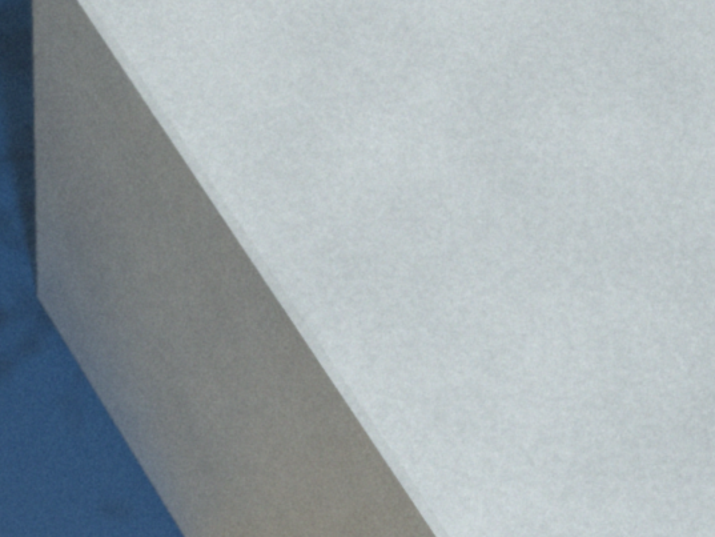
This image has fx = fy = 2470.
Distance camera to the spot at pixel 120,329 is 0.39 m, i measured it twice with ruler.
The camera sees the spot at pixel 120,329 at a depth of 0.39 m.
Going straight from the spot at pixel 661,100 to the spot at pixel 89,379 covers 0.12 m.
